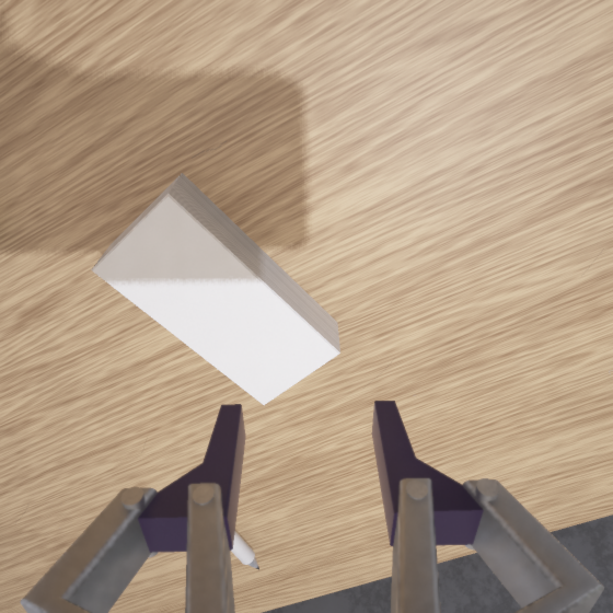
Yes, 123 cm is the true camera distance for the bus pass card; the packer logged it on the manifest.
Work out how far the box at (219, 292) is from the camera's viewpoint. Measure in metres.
0.24 m
